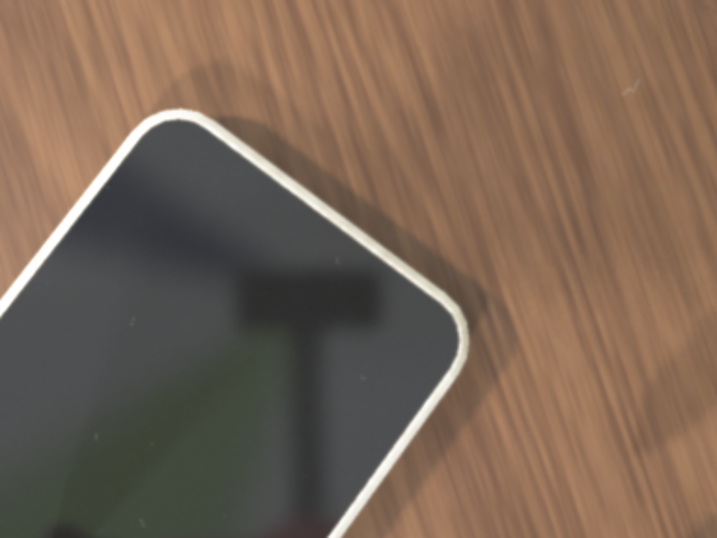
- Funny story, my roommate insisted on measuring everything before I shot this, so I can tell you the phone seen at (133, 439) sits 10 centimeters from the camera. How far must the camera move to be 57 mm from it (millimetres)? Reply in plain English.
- It works out to 43 mm.
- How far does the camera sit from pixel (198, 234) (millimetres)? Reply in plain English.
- The camera is 102 mm from pixel (198, 234).
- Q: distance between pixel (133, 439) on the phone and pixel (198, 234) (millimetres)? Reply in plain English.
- It comes to 30 mm.
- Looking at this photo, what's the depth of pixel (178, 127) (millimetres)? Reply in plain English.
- It's 102 mm away.
